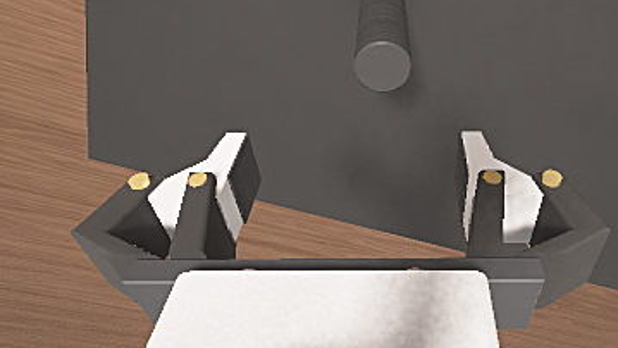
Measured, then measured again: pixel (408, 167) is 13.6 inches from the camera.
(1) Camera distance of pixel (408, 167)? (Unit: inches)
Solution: 13.6 inches
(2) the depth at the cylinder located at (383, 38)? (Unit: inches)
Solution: 7.4 inches
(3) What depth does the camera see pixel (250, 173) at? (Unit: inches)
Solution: 5 inches
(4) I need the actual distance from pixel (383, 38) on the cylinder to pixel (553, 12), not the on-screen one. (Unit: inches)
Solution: 5.3 inches
